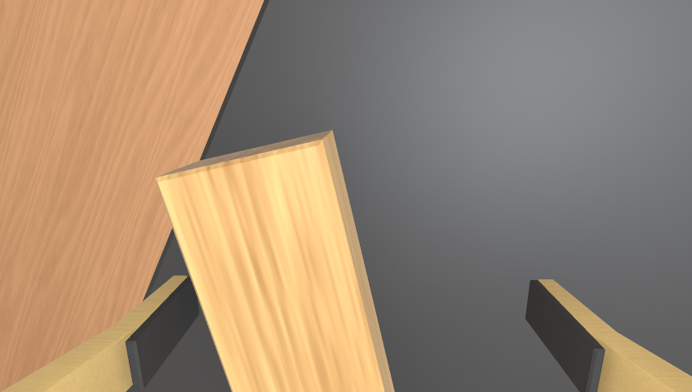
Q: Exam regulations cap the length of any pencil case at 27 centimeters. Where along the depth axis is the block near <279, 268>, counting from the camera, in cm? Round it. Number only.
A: 9
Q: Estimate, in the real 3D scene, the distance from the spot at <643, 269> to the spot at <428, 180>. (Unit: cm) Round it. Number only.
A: 7
